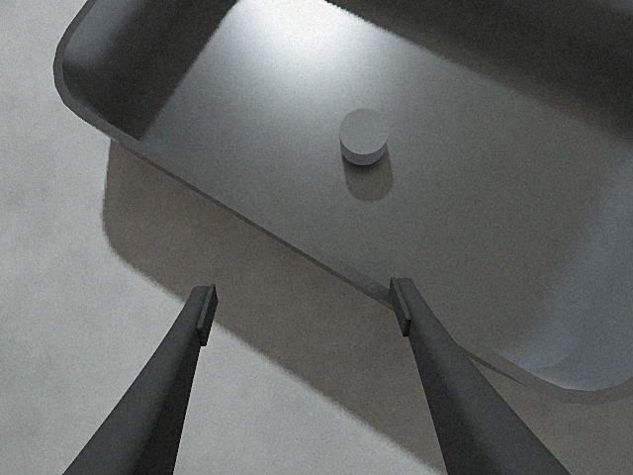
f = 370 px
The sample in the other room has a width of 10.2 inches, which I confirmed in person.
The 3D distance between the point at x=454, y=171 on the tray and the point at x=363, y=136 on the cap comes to 2.2 inches.
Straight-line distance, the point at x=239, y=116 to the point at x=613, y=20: 8 inches.
